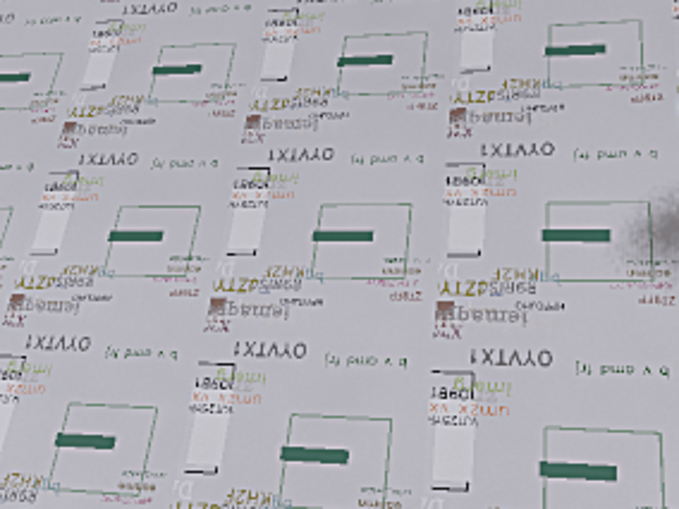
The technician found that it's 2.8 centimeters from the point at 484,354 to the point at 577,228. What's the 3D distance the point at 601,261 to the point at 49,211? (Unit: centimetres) 10.6
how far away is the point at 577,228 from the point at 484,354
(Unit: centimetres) 2.8
